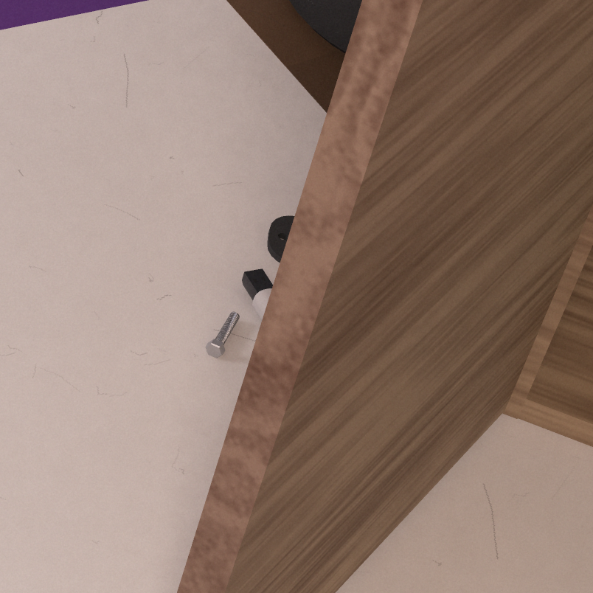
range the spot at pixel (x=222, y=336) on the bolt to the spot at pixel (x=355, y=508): 0.14m
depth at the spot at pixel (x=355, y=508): 0.75m
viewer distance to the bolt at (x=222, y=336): 0.87m
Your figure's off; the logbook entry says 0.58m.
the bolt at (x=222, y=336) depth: 0.58m
